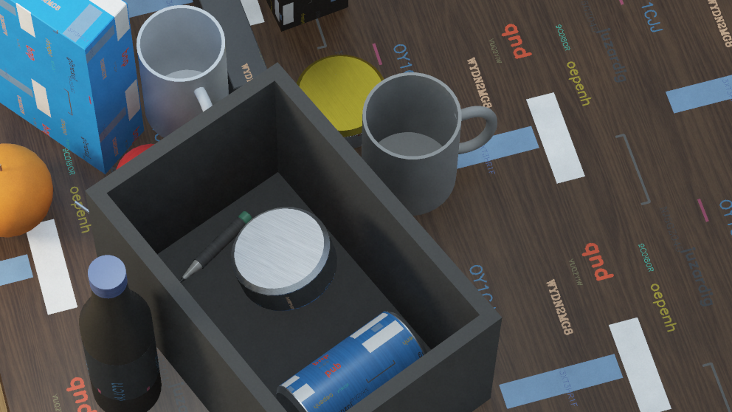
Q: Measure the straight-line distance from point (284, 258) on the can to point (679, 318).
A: approx 1.2 feet
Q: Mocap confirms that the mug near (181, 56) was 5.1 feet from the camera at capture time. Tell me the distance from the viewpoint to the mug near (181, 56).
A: That's 5.1 feet.
